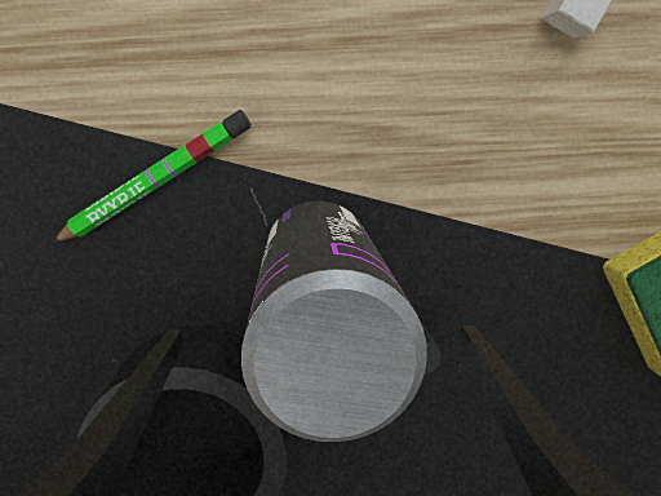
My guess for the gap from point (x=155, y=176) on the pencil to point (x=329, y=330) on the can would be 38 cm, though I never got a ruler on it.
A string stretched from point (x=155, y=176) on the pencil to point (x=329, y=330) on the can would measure 15 cm.
